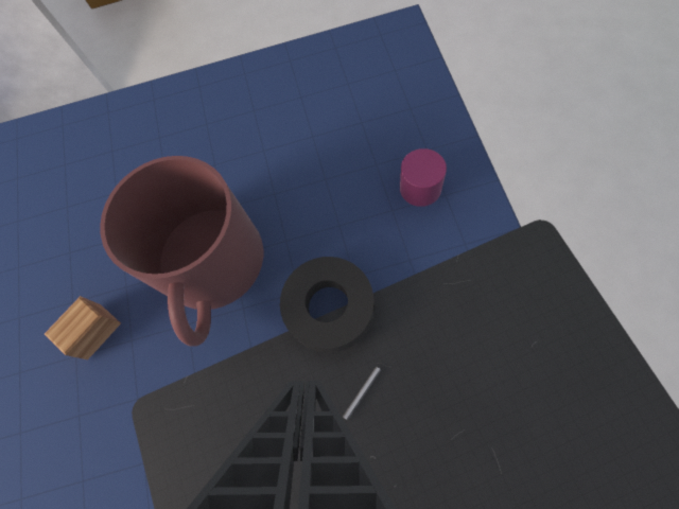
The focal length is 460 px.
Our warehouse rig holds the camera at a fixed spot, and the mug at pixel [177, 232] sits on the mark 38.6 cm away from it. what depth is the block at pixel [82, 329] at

33.7 cm

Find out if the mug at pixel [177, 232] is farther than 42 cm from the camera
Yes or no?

no

